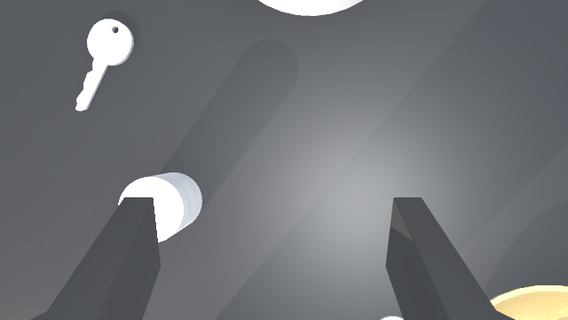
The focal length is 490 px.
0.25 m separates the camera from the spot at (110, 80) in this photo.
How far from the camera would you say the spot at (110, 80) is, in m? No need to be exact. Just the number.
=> 0.25
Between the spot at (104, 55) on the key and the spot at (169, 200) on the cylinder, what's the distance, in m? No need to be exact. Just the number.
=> 0.09
